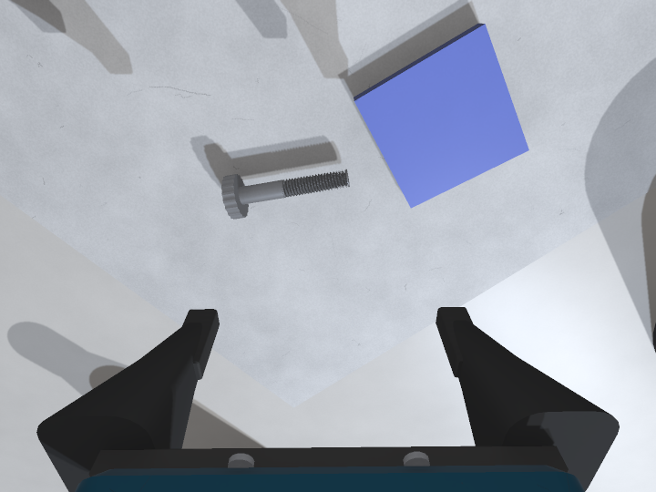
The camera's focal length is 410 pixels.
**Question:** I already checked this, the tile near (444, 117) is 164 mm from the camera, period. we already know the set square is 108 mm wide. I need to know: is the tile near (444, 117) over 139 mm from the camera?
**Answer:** yes

